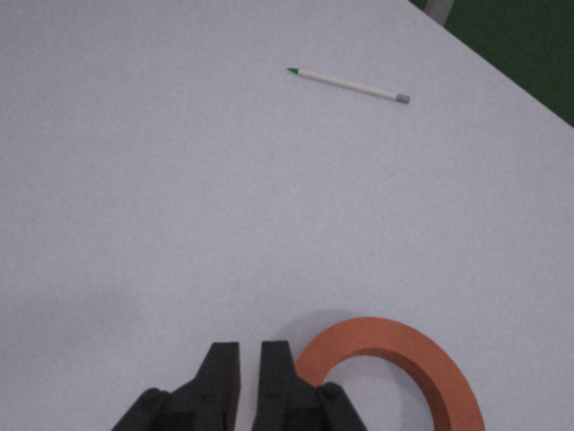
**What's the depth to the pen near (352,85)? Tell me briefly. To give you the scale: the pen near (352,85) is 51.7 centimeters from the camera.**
No need to estimate: it's 51.7 centimeters.

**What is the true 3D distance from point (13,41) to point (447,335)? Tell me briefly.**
76.3 centimeters

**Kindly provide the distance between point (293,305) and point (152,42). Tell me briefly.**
It comes to 50.7 centimeters.

